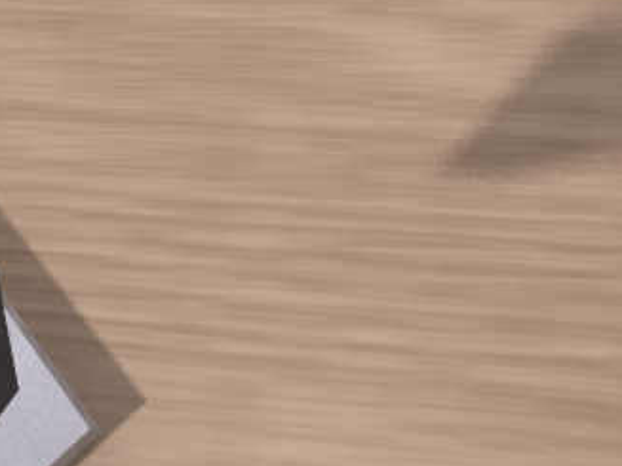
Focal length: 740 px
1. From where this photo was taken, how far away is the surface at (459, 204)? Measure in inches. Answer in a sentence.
Along the camera's viewing axis, the surface at (459, 204) is 5 inches out.
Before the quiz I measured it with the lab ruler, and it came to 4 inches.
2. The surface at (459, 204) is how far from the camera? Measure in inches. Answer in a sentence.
Relative to the camera, the surface at (459, 204) sits at a depth of 4 inches.
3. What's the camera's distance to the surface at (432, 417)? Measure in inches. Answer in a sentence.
The surface at (432, 417) sits 4 inches from the camera.
